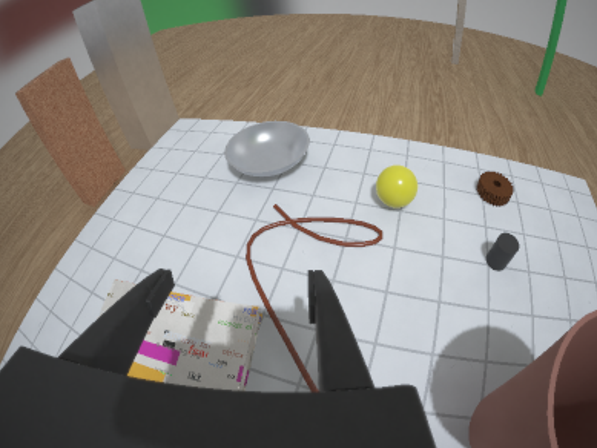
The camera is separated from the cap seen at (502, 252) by 20.8 cm.
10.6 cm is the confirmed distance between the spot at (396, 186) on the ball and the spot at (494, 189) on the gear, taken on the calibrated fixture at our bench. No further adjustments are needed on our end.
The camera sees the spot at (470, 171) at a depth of 28.1 cm.
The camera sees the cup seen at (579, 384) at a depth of 10.3 cm.
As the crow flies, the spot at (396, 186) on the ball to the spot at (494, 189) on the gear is 10.6 cm.
